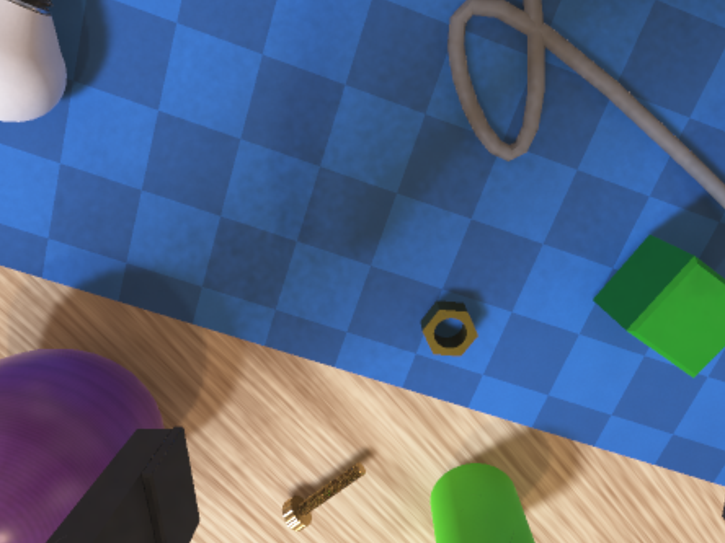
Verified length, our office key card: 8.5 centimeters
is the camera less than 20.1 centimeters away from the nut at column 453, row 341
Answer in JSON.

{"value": true}

